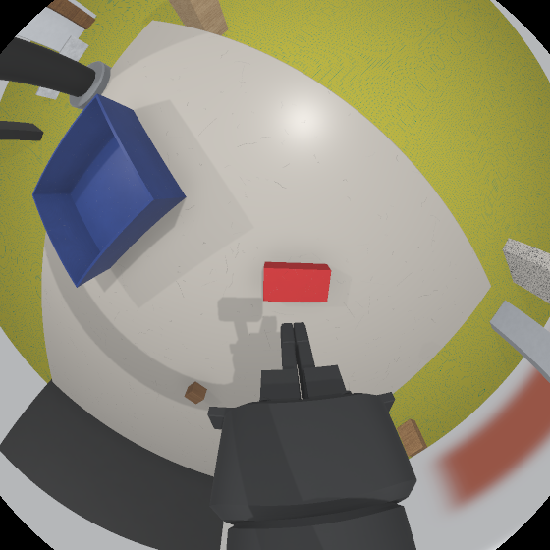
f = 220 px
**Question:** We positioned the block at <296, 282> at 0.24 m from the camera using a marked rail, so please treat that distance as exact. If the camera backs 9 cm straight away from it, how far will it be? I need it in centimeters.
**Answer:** 33 cm

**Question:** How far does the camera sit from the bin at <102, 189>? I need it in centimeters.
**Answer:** 21.8 cm

